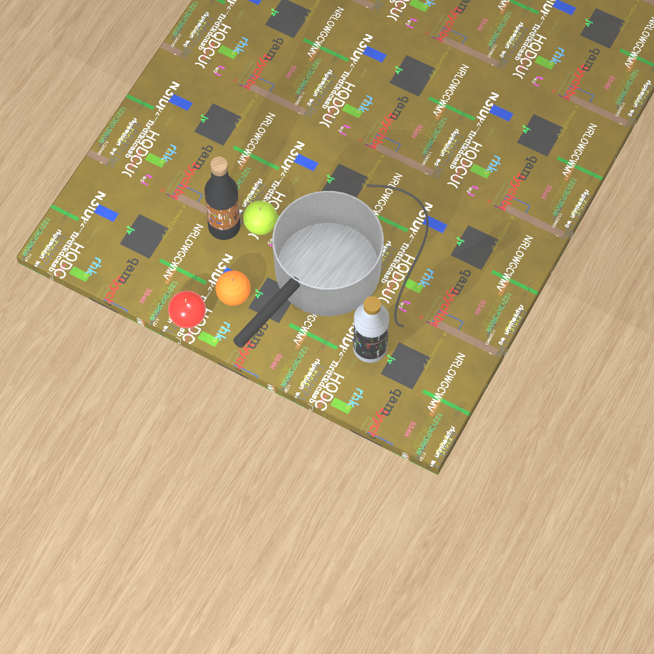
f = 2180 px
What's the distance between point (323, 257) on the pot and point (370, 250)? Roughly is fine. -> 9 cm
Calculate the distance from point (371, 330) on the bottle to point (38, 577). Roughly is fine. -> 123 cm
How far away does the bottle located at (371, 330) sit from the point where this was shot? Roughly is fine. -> 382 cm
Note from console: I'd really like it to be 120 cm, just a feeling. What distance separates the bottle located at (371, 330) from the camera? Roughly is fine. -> 382 cm
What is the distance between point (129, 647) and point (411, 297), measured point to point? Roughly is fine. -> 112 cm
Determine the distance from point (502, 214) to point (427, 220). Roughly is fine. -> 14 cm
